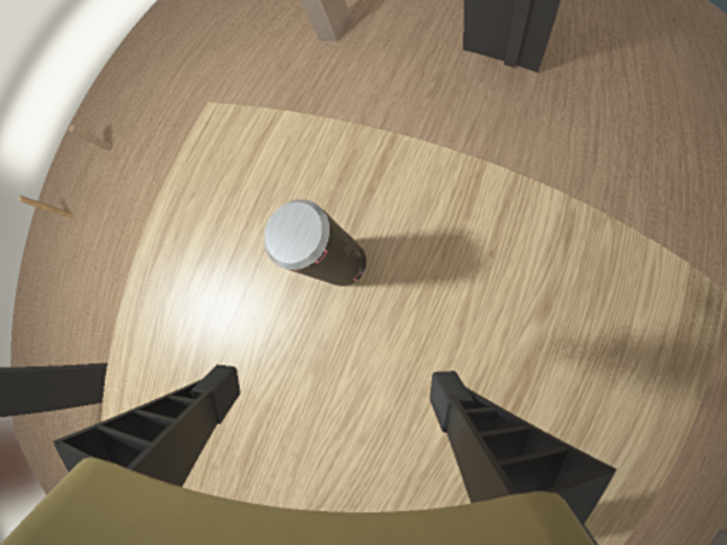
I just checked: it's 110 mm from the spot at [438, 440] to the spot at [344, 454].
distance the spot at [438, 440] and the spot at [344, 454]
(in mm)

110 mm

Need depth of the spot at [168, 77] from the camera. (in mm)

1805 mm from the camera.

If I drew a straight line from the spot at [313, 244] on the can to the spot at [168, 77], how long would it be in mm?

2725 mm

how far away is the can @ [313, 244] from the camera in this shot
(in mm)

Depth: 212 mm.

